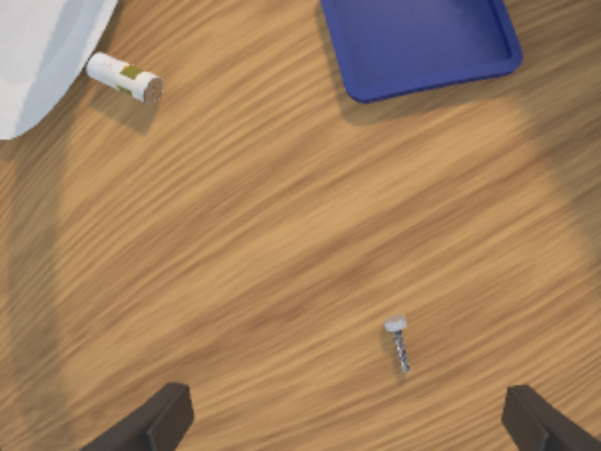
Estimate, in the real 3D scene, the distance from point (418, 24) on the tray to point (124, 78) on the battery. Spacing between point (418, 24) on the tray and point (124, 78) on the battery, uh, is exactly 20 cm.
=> 20 cm
